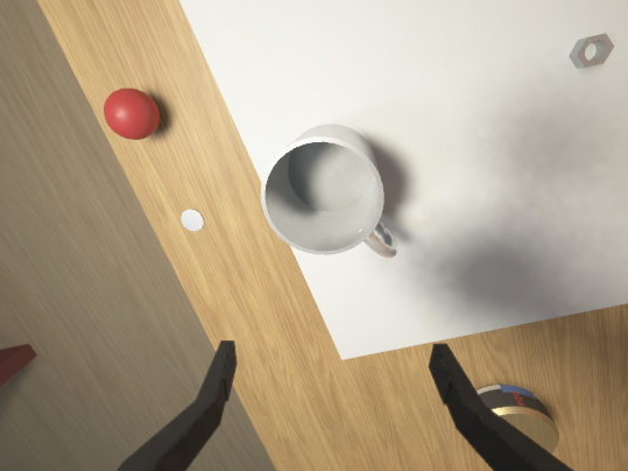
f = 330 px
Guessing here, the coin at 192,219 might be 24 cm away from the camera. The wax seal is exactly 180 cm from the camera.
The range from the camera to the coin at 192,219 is 32.8 cm.
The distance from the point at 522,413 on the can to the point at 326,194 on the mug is 28.4 cm.
